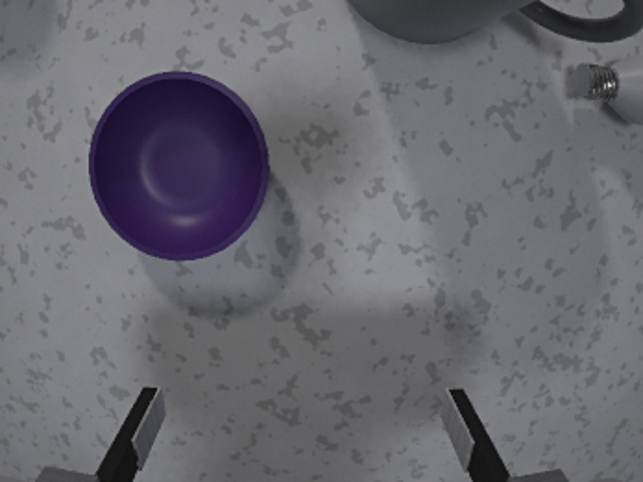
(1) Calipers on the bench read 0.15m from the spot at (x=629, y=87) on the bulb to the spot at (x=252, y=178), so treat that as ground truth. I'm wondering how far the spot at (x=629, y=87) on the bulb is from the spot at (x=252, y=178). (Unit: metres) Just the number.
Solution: 0.15
